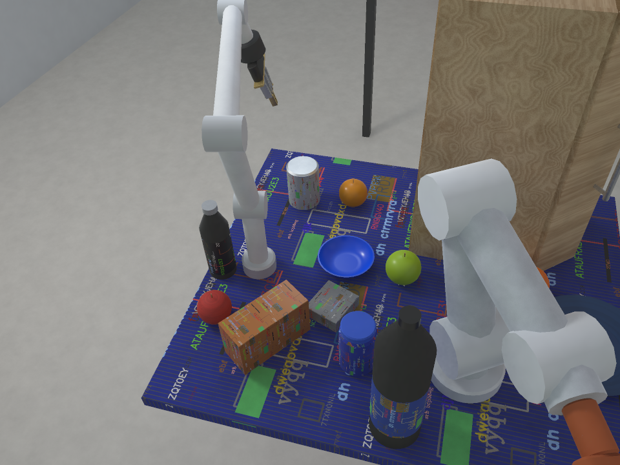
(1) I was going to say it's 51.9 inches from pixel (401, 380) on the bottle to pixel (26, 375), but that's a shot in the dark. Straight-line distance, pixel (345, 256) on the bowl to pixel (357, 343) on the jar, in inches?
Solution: 12.2 inches.
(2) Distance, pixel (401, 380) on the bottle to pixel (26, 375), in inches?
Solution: 66.7 inches.
